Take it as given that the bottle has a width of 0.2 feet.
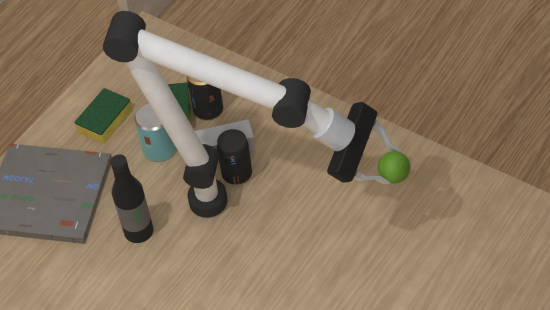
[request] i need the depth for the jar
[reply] approx. 7.5 feet
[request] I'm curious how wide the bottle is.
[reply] 0.2 feet
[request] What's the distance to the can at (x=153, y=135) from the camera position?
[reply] approx. 7.7 feet
